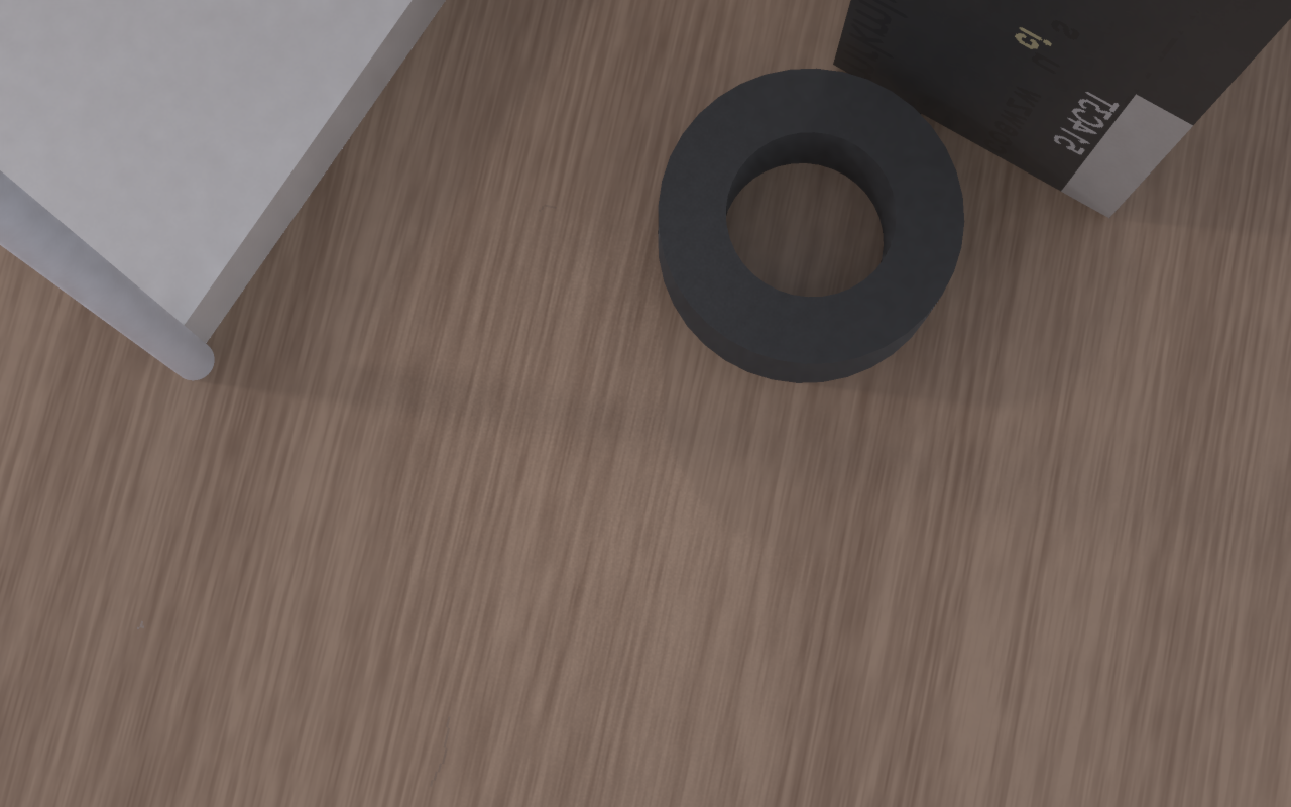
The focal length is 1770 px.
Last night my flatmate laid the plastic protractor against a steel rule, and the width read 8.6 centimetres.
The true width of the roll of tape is 5.7 centimetres.
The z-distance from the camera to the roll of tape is 33.7 centimetres.
